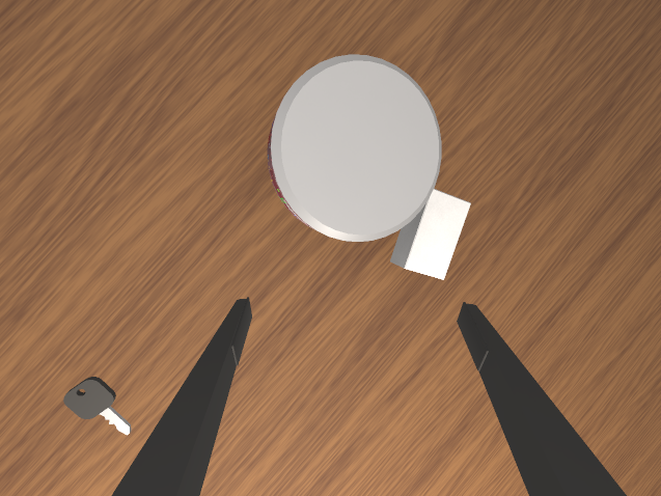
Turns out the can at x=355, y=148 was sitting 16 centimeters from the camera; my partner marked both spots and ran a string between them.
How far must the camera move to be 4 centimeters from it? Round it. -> Going by the figure you gave, it's 12 centimeters.
